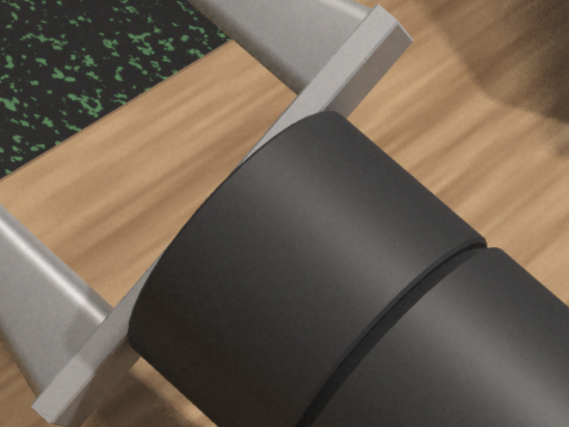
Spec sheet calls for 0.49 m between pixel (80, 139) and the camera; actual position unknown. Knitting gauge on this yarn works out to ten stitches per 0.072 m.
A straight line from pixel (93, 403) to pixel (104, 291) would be 0.099 m long.
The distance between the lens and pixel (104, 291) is 0.63 m.
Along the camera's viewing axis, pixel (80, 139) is 0.674 m out.
